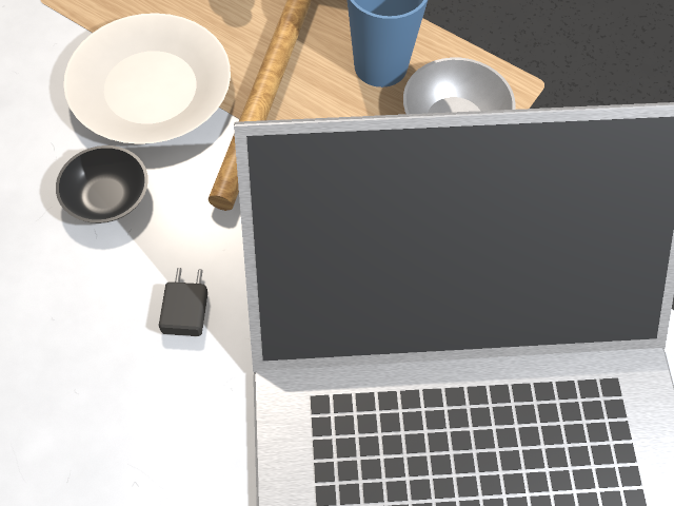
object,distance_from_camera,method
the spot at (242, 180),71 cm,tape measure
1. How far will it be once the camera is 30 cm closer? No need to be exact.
41 cm.
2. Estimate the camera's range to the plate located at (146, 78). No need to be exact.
95 cm.
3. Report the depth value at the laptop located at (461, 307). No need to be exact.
77 cm.
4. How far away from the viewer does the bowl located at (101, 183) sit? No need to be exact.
88 cm.
